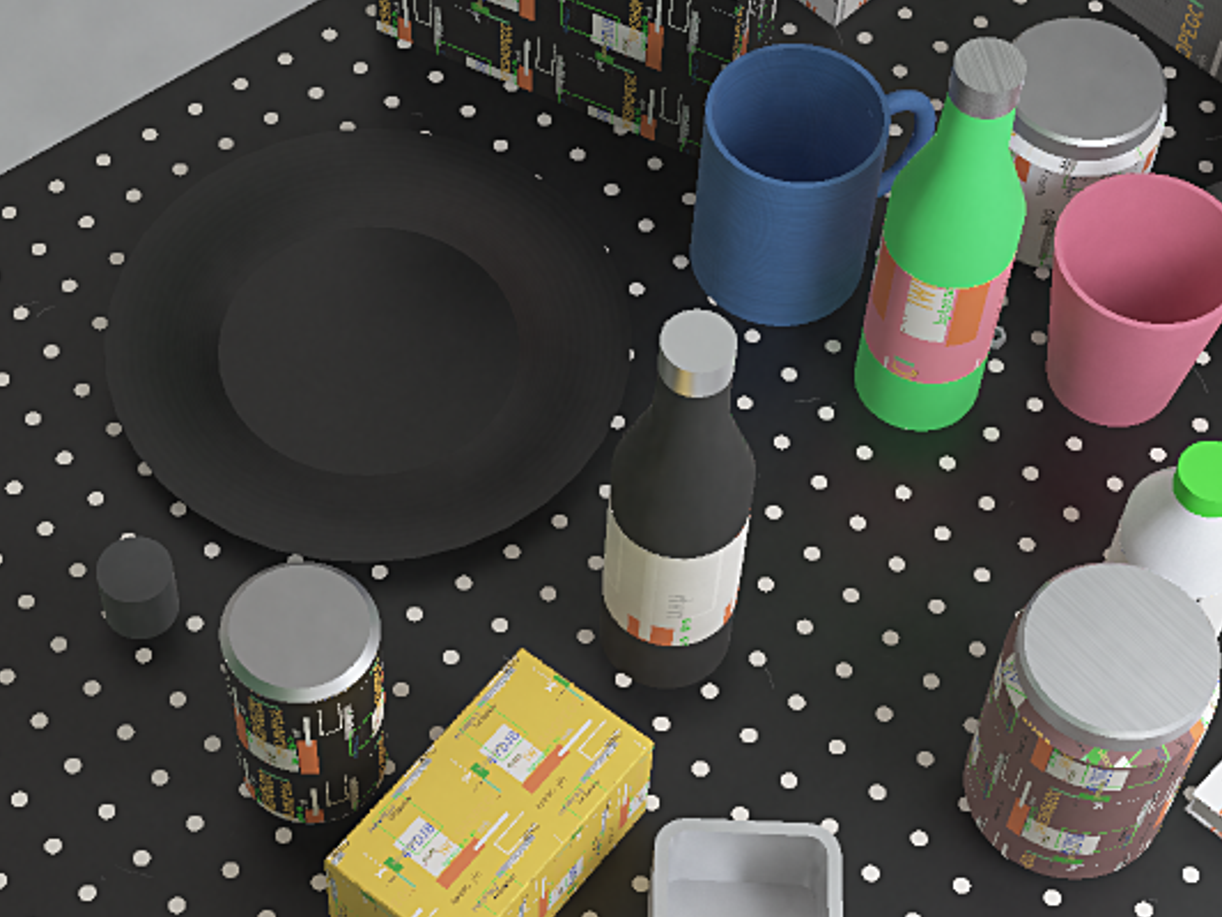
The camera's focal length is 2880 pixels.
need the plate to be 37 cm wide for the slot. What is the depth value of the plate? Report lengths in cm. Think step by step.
Actual size ≈ 25.1 cm
Endpoints: (106, 345), (630, 345)
Apparent size = 630 − 106 = 524 px
Distance = focal length × actual size ÷ apparent size = 2880 × 25.1 ÷ 524 = 138.0 cm
